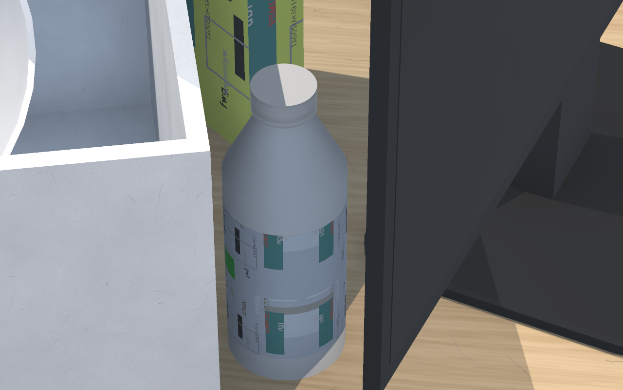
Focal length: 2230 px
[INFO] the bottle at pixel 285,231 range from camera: 101.8 cm.
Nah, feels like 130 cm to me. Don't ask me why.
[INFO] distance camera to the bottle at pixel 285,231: 101.8 cm.
